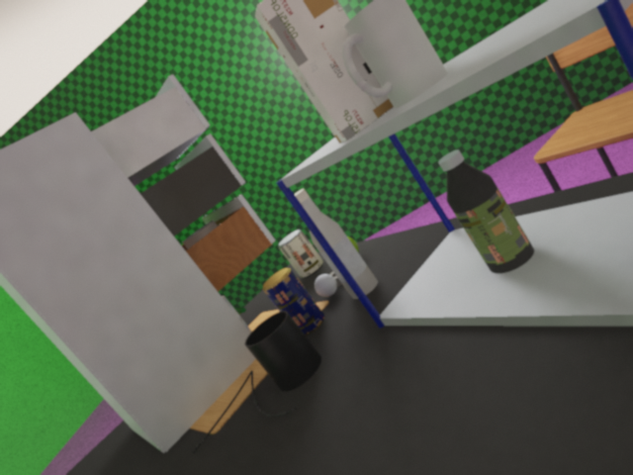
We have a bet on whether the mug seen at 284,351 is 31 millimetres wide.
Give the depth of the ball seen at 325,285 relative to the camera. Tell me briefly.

The depth of the ball seen at 325,285 is 988 millimetres.

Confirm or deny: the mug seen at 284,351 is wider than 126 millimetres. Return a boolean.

False

